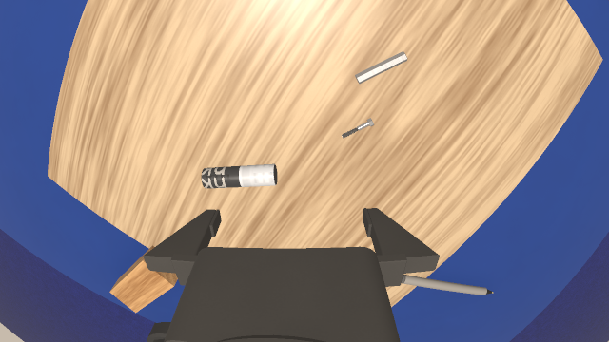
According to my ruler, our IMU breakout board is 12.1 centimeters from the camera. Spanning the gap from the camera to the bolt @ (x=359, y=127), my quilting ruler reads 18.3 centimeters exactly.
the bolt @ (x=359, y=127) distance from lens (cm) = 18.3
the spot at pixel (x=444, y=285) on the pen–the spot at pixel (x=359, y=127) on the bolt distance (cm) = 16.8
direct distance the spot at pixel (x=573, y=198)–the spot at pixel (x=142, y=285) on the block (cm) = 41.3
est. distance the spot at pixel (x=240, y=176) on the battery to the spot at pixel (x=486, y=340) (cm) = 36.7
